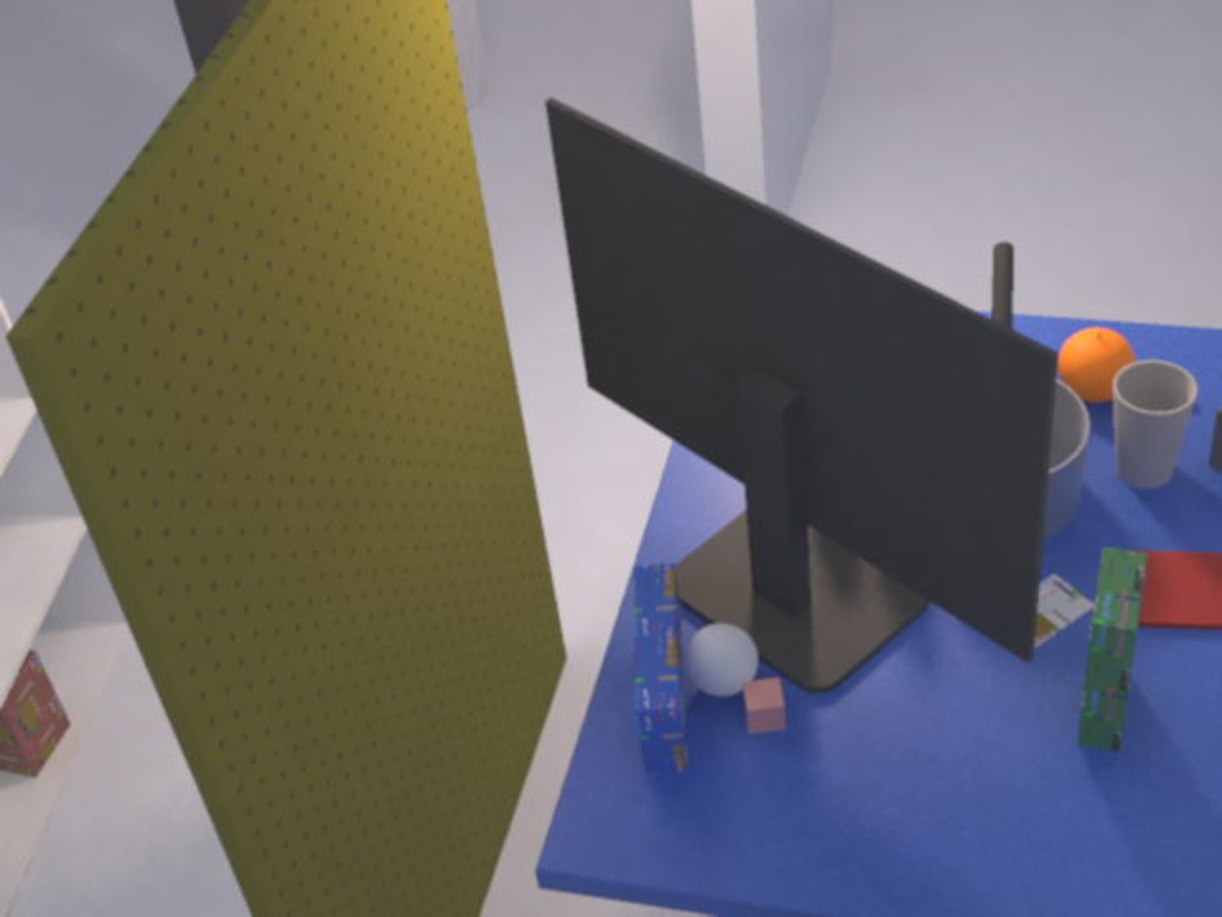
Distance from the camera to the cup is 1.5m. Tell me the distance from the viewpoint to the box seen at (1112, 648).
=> It's 1.3m away.
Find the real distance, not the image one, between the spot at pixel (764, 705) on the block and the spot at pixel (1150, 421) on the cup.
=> 0.4m
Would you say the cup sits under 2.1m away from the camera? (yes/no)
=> Yes
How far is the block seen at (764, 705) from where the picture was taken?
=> That's 1.4m.
